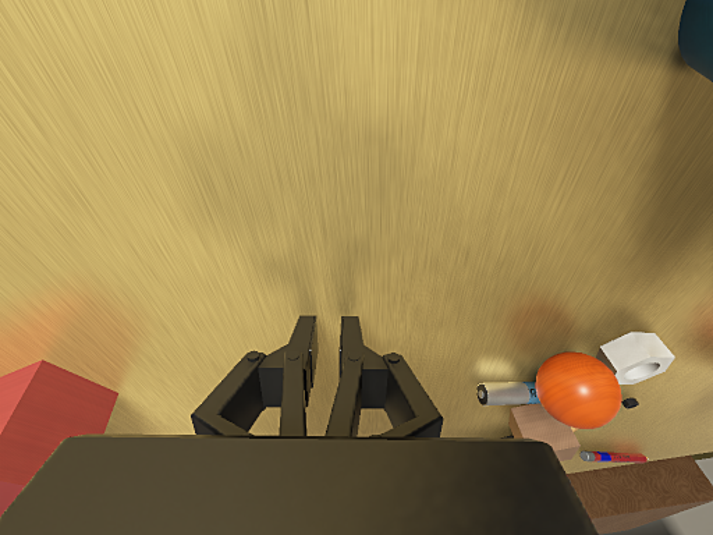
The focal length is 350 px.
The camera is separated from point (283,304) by 6.1 inches.
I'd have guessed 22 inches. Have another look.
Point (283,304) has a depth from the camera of 6.1 inches.
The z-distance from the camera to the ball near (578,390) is 7.5 inches.
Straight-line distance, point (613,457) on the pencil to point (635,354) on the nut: 11.4 inches.
